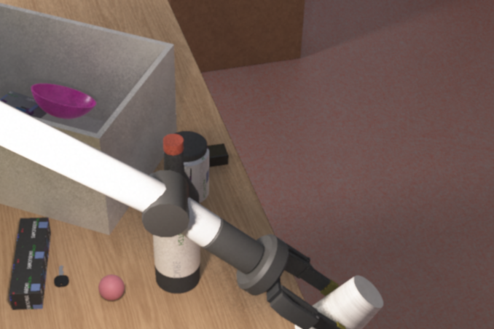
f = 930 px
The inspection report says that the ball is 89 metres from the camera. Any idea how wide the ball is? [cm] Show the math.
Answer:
89 metres can't be right, so I'll go by the picture.
Depth ≈ 153.0 cm
Edges: (98, 287), (124, 287)
Apparent size = 124 − 98 = 26 px
True size = depth × apparent size ÷ focal length = 153.0 × 26 ÷ 930 = 4.3 cm
